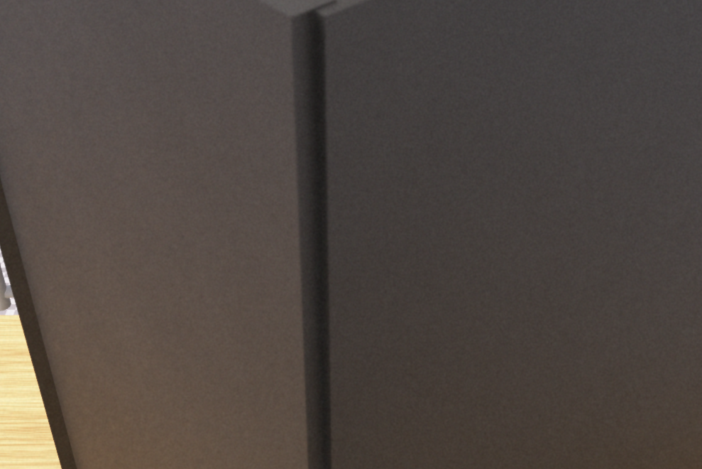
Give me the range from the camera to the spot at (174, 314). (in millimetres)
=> 330
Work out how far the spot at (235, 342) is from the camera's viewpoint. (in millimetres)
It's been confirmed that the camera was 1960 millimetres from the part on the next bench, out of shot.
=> 299
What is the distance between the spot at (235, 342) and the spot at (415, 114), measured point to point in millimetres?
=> 98
